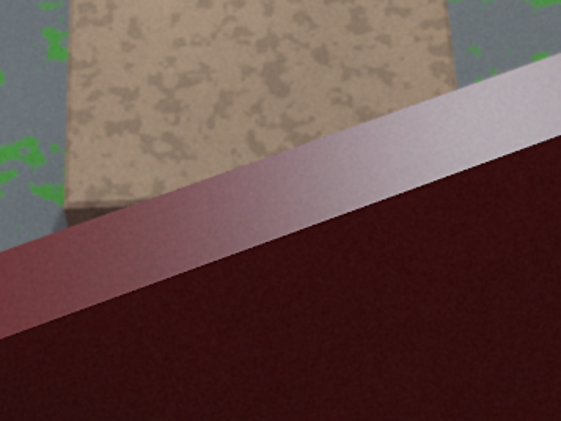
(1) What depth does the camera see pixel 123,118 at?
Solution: 300 millimetres
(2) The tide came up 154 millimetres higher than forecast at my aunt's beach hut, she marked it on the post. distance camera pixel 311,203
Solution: 201 millimetres
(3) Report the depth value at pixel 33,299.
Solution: 195 millimetres
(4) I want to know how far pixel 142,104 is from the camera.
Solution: 301 millimetres
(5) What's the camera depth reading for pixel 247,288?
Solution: 206 millimetres
